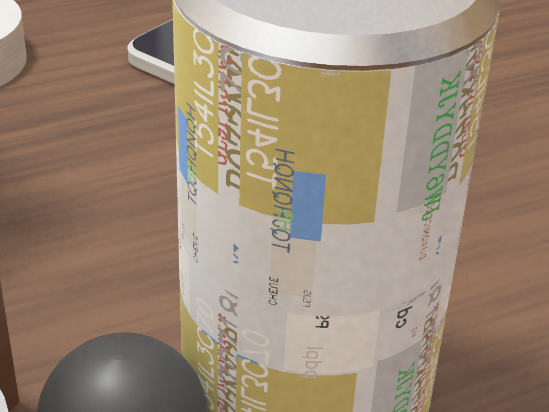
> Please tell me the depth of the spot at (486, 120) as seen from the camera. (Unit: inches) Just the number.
15.7
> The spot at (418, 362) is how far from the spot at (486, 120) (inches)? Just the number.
7
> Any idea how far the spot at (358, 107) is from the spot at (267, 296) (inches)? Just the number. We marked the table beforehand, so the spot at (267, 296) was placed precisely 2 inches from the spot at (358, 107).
2
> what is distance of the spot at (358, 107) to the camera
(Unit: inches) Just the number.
7.6
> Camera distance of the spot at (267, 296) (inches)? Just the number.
8.8
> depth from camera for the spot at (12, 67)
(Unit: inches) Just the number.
16.2
